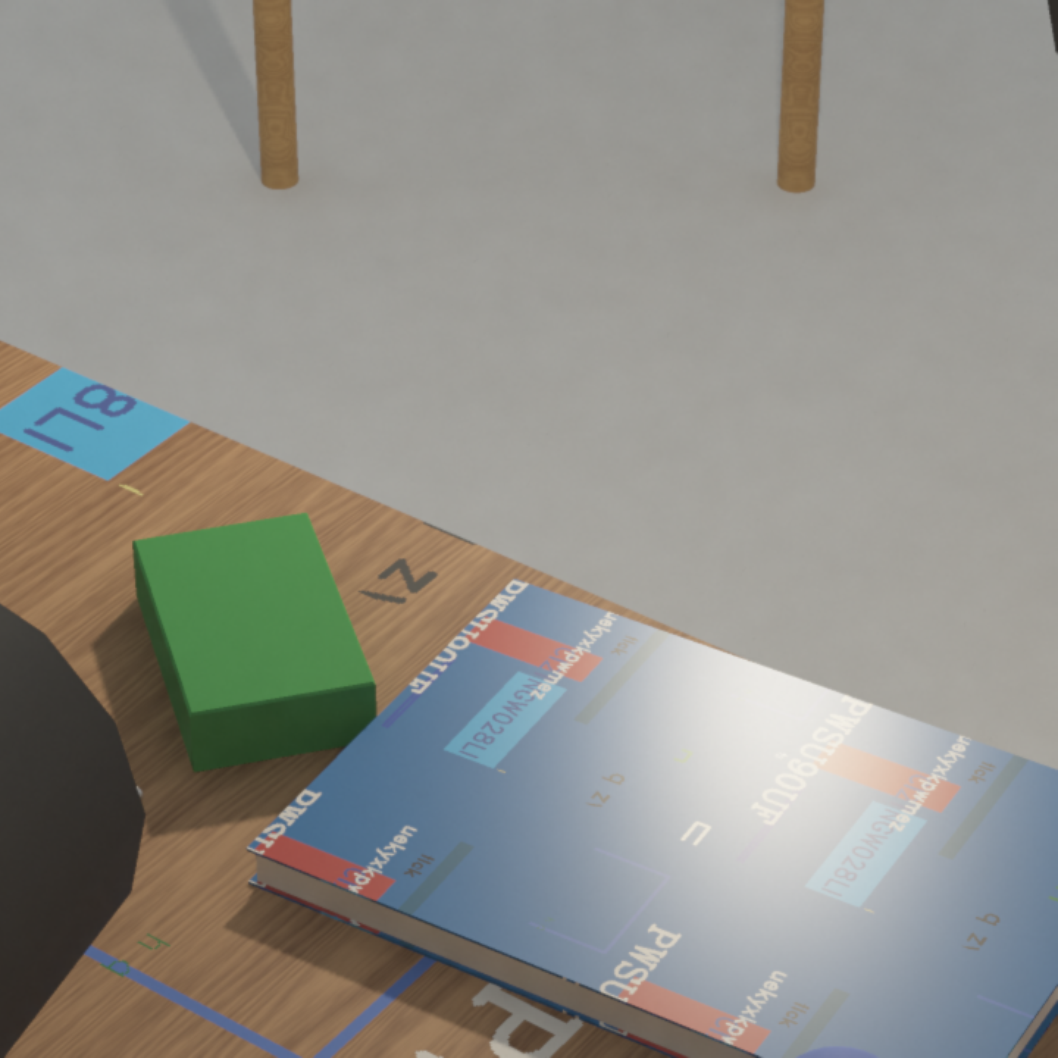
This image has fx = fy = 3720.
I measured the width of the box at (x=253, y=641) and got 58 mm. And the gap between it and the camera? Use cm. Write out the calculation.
Real size = 5.8 cm, as given
Edges: (160, 669), (344, 609)
Apparent size = sqrt((344 - 160)^2 + (669 - 609)^2) = 194 px
Depth = focal length * real size / apparent size = 3720 * 5.8 / 194 = 111.2 cm
